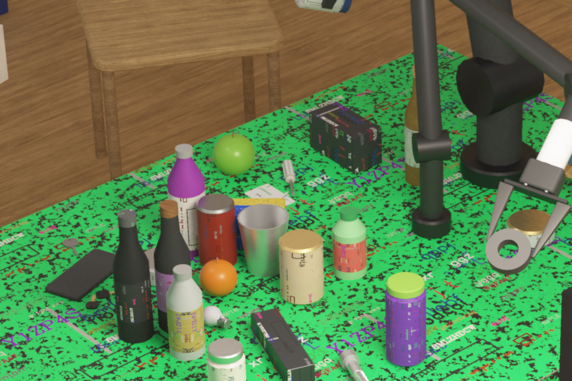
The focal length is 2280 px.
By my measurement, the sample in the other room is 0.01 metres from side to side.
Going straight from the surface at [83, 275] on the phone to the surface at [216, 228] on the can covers 0.25 metres.
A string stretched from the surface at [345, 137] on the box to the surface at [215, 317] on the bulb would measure 0.57 metres.
